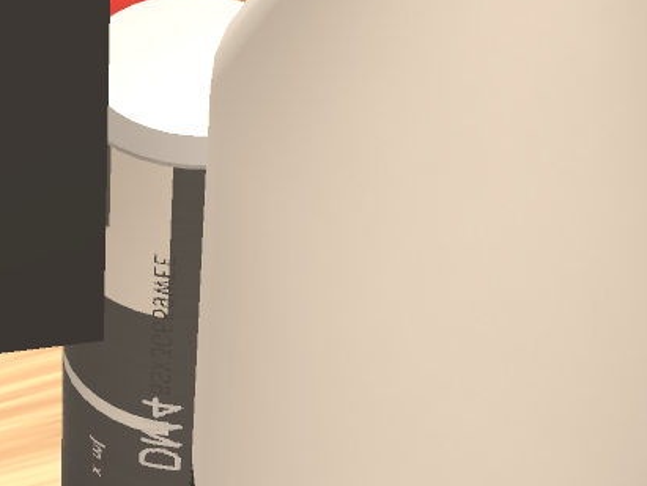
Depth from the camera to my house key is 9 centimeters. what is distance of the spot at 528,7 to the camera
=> 39.7 centimeters
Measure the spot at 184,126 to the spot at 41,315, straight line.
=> 4.7 centimeters
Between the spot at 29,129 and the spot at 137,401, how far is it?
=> 10.5 centimeters
